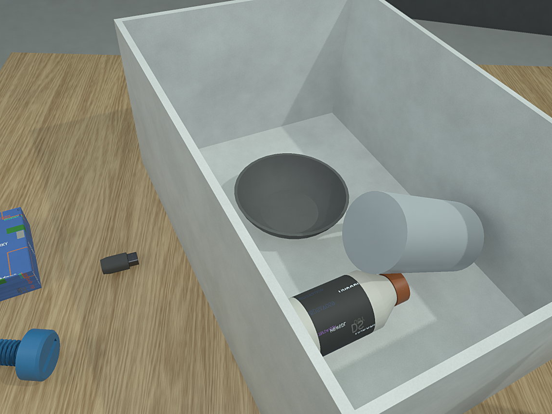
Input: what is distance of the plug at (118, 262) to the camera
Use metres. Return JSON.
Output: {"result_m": 0.426}
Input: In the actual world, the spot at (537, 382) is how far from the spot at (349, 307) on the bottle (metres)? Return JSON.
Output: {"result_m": 0.176}
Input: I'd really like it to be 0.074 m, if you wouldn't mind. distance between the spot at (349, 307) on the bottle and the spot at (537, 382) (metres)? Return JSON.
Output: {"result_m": 0.176}
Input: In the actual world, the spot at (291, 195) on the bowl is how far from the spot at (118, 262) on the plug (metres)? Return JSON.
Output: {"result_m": 0.19}
